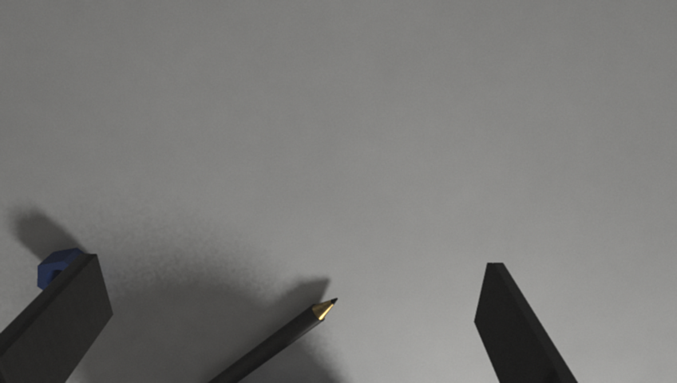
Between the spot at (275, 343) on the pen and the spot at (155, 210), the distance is 0.08 meters.
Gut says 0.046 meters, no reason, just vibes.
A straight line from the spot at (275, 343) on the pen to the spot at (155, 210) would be 0.08 meters long.
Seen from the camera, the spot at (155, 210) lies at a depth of 0.166 meters.
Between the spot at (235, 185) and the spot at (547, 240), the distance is 0.131 meters.
